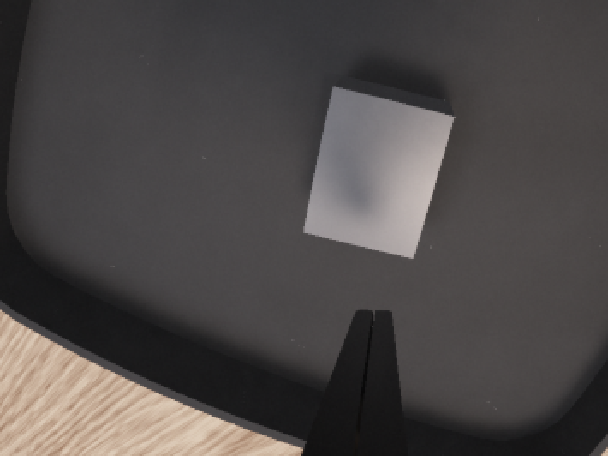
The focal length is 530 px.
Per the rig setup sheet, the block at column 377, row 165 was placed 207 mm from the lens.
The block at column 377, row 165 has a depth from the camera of 207 mm.
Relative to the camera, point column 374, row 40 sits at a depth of 212 mm.
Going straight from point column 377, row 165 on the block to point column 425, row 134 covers 23 mm.
